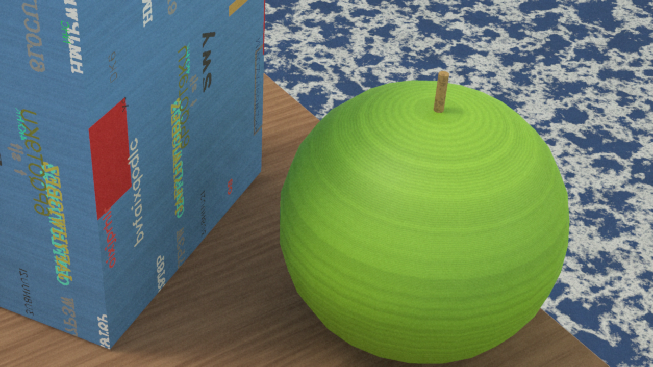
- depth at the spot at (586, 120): 203 cm
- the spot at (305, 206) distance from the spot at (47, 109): 6 cm
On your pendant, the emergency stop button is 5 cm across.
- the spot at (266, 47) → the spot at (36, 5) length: 198 cm
